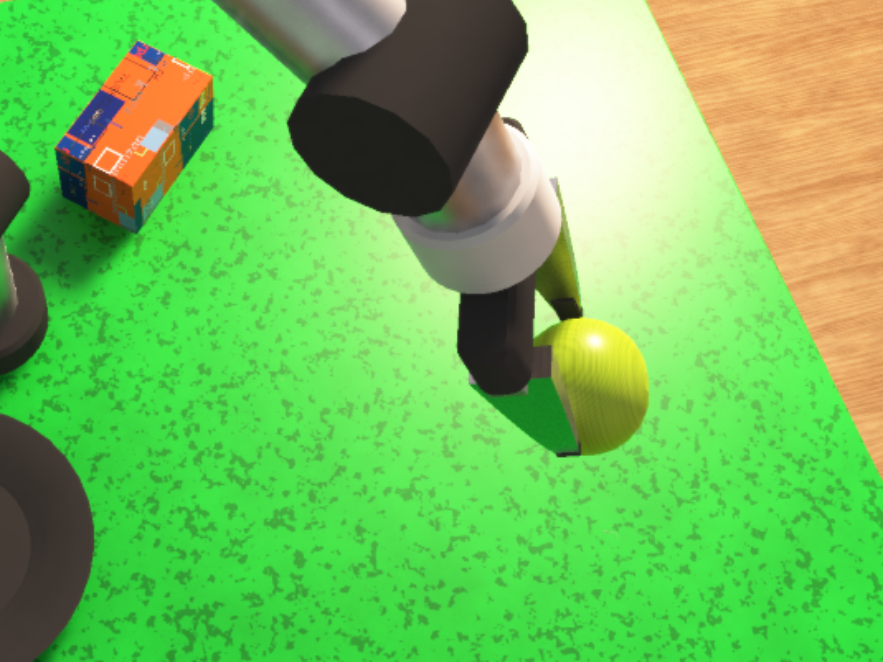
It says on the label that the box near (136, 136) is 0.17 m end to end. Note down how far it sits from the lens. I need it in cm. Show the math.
True size = 17.0 cm, as given
Edge pixels: (84, 207), (186, 65)
Size in the image = sqrt((186 - 84)**2 + (207 - 65)**2) = 175 px
Focal length ~ 1570 px
Depth = focal length * true size / size in the image = 1570 * 17.0 / 175 = 152.5 cm
